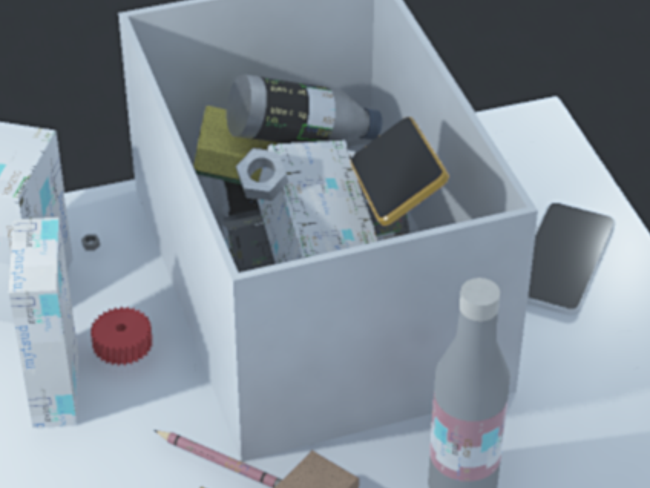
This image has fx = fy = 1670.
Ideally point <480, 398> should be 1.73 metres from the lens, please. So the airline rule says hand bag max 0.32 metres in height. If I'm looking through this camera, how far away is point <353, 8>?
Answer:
1.65 metres
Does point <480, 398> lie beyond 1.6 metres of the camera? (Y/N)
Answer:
N
